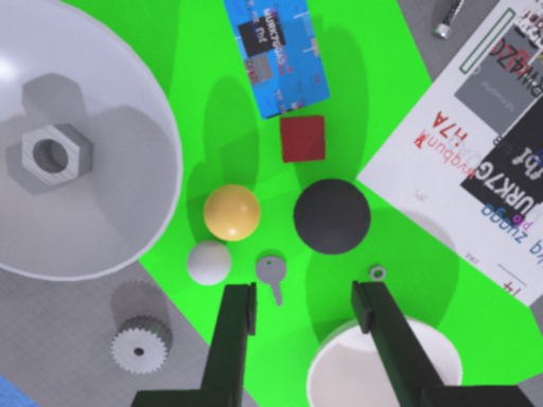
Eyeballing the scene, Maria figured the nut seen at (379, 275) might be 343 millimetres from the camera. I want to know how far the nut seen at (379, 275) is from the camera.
281 millimetres
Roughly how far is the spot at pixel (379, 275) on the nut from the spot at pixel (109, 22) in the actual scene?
287 millimetres
